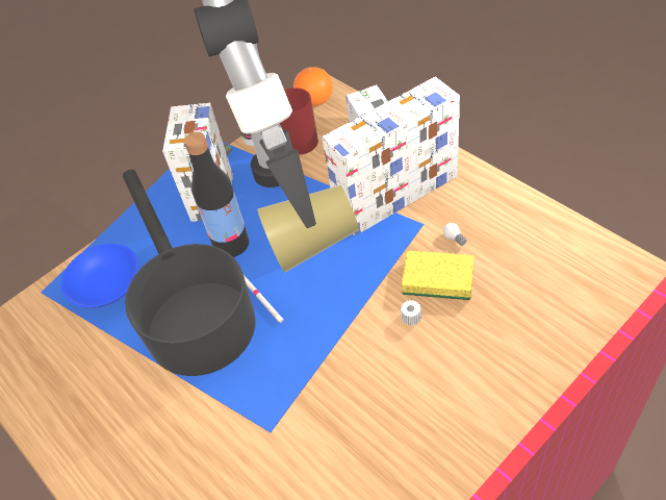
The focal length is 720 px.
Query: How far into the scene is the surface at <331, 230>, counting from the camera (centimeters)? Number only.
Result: 90.4
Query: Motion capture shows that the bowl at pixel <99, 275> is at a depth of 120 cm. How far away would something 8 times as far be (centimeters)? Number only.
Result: 960
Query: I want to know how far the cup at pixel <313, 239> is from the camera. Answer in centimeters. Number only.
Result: 92.5
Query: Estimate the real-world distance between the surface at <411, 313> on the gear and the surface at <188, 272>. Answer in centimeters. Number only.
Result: 35.6
